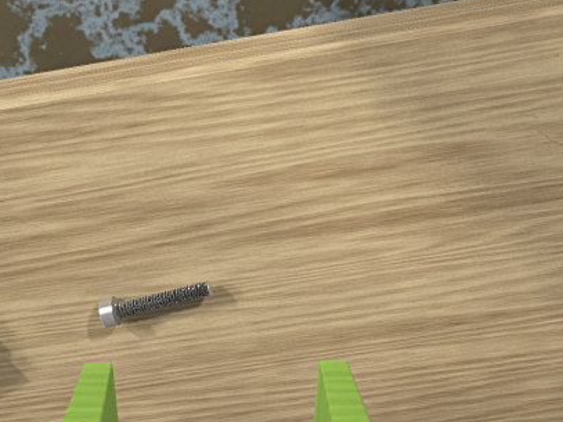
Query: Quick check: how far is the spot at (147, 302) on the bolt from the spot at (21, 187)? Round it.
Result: 5 cm
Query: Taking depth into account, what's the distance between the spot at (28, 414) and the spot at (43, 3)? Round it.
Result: 77 cm
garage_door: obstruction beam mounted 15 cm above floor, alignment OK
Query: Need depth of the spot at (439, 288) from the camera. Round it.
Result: 22 cm
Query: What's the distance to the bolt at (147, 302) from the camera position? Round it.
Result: 20 cm
